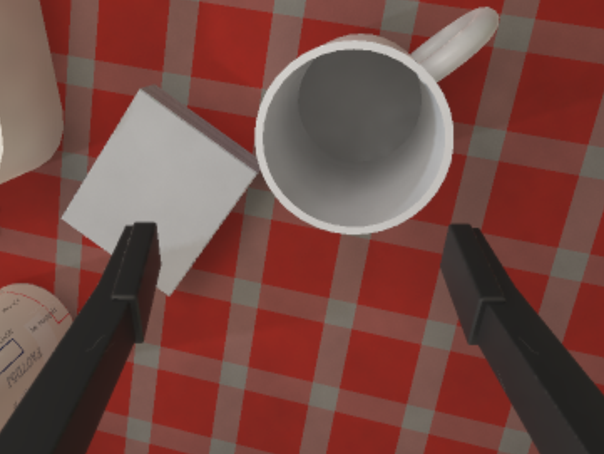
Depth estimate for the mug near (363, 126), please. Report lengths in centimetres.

32.4

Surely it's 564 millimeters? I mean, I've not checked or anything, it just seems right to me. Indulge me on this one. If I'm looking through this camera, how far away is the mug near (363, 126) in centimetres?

32.4

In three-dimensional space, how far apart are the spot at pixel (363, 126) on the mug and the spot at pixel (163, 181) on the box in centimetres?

11.6

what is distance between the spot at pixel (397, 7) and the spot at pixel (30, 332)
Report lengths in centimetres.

28

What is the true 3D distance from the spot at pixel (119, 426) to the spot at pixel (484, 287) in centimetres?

34.6

